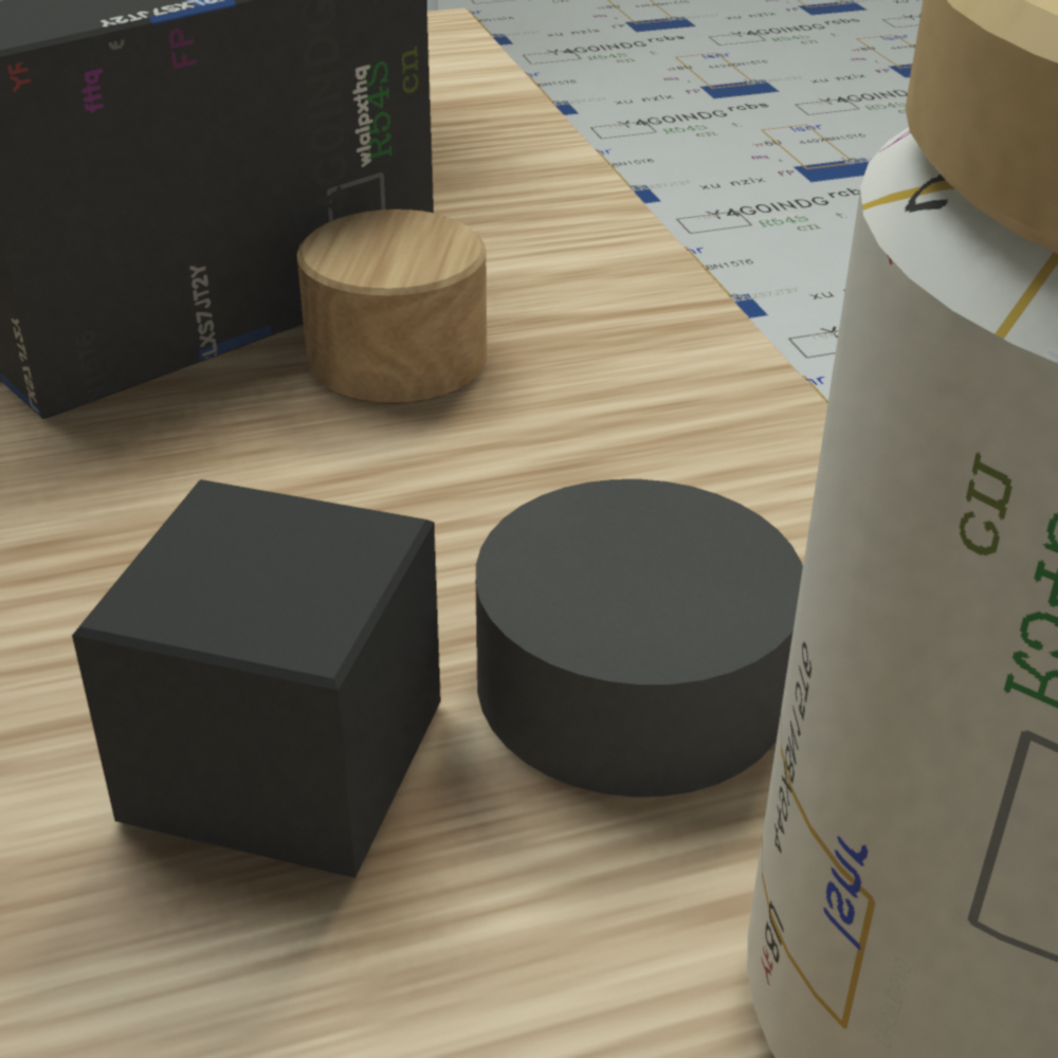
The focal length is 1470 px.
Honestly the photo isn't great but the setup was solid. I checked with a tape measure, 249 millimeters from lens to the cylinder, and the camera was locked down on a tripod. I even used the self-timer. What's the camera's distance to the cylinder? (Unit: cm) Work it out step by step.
Depth ~ 24.9 cm (from the question)
There's nothing to calculate: the depth is 24.9 cm.
